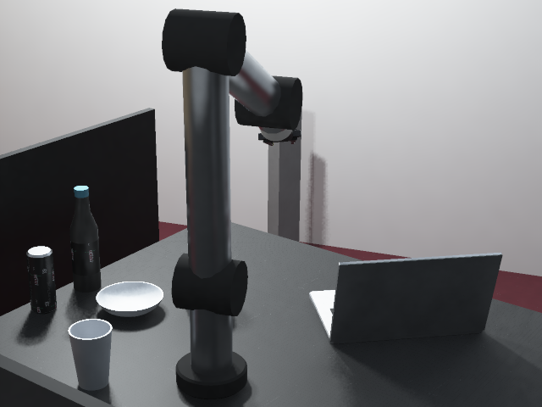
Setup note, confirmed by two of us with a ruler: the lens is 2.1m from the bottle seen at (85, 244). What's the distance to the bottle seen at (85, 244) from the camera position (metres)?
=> 2.1m
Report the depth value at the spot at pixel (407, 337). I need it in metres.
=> 2m
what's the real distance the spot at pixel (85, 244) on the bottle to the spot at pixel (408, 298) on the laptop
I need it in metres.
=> 0.7m
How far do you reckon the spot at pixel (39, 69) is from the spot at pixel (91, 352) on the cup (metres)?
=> 3.1m
